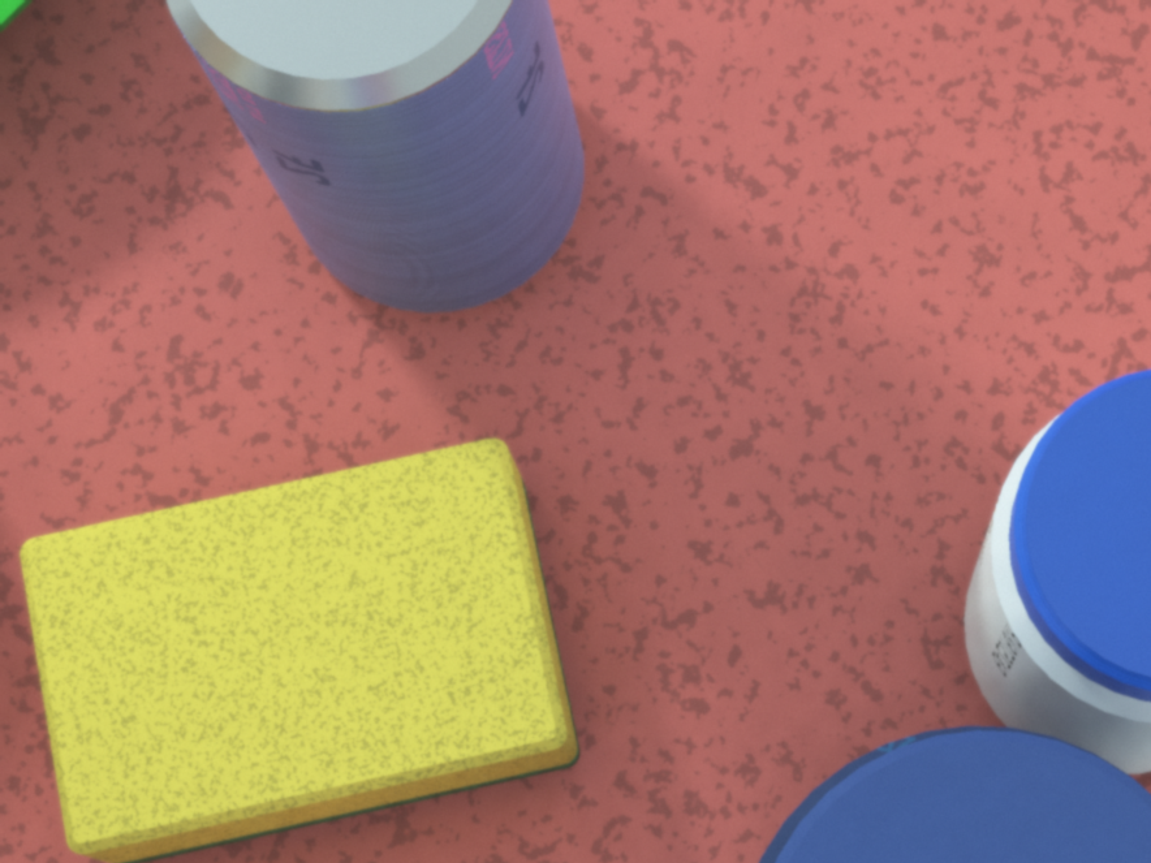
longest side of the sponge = 10 centimetres
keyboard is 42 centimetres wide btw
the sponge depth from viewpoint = 49 centimetres
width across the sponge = 7 centimetres
